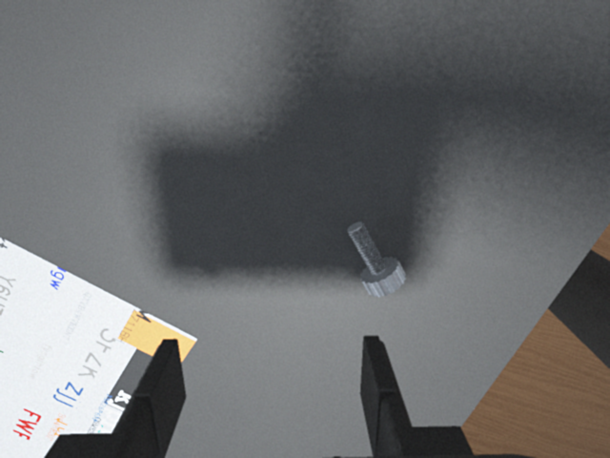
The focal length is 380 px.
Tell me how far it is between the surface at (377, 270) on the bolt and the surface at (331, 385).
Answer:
82 millimeters.
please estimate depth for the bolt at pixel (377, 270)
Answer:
170 millimeters.
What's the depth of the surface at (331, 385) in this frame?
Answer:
212 millimeters.
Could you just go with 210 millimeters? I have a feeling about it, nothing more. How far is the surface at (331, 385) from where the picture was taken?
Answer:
212 millimeters.
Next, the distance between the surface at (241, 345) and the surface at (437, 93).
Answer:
153 millimeters.
